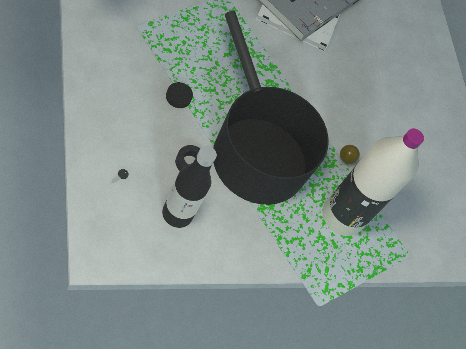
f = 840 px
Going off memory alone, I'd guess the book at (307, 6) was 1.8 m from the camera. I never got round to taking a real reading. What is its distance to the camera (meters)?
approx. 1.9 m

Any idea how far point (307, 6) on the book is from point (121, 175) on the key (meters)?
approx. 0.6 m

